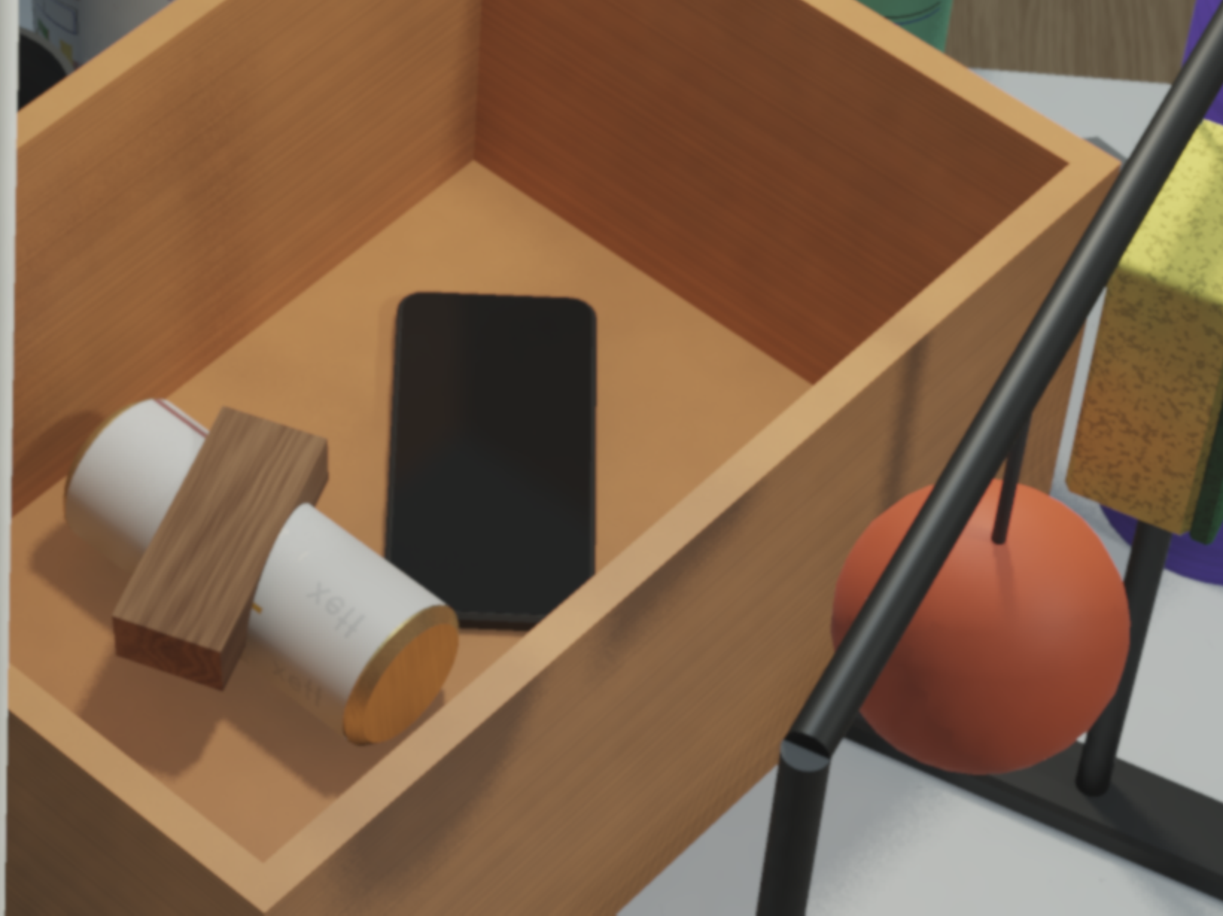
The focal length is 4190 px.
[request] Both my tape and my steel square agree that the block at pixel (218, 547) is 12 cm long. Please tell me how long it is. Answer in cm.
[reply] 12
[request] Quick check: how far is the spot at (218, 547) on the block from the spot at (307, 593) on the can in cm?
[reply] 4.3
